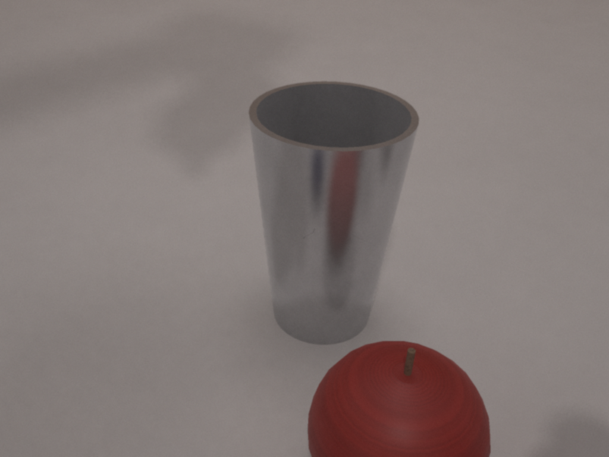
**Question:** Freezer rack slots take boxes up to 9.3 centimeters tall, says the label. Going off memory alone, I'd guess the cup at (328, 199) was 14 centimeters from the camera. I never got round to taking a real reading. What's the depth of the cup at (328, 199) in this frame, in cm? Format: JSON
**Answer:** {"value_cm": 23.4}

